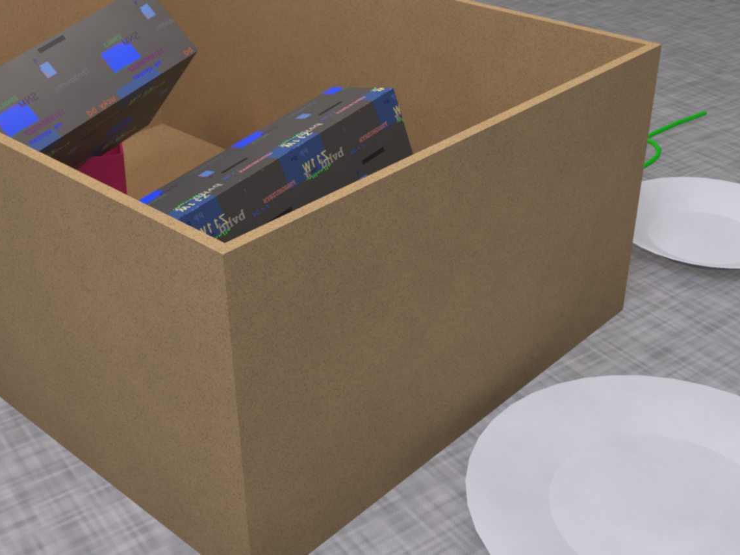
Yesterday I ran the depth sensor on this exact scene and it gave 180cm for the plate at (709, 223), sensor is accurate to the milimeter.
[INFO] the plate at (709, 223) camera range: 180cm
